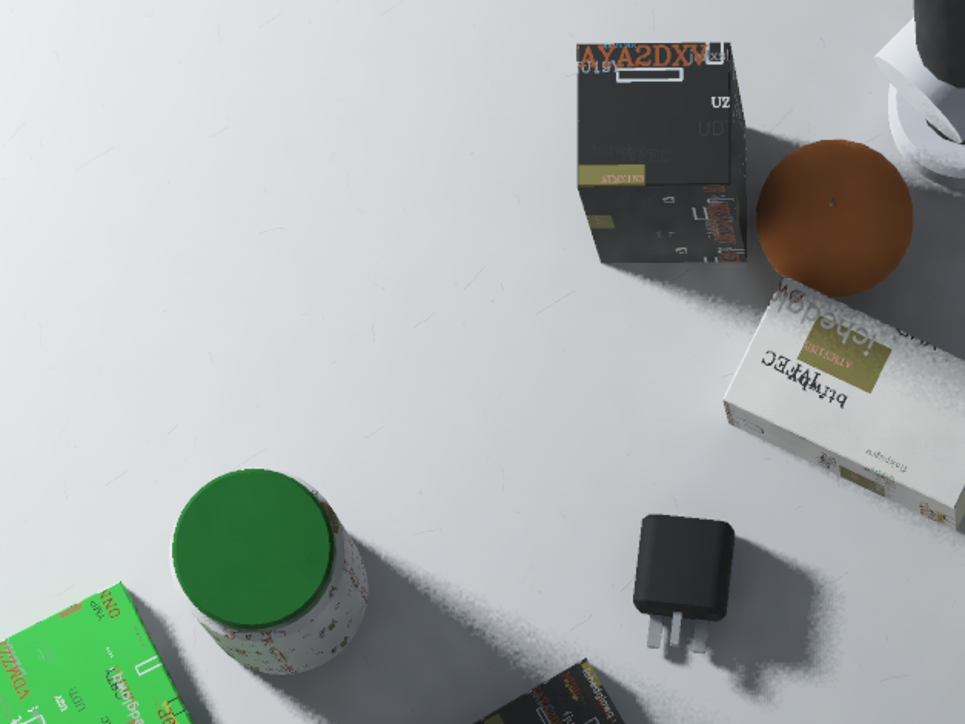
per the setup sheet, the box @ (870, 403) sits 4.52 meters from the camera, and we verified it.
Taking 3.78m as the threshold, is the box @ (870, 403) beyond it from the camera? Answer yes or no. Yes.
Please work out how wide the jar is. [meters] 0.1
